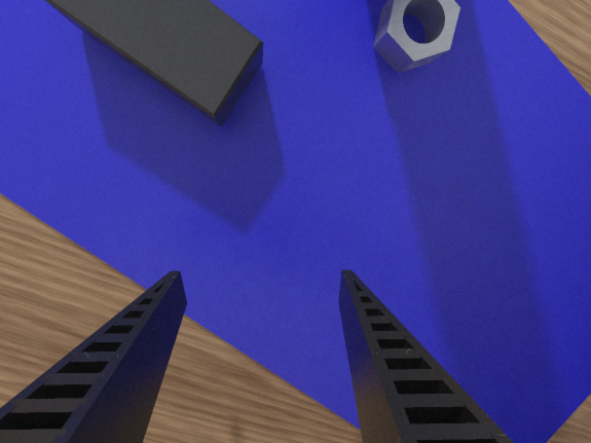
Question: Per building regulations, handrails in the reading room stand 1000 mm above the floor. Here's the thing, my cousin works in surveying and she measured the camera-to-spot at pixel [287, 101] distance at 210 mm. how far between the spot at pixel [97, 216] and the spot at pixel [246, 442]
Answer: 215 mm

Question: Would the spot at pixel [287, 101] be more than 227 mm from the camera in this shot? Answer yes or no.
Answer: no

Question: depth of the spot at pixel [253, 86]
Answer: 206 mm

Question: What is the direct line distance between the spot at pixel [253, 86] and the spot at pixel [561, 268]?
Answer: 291 mm

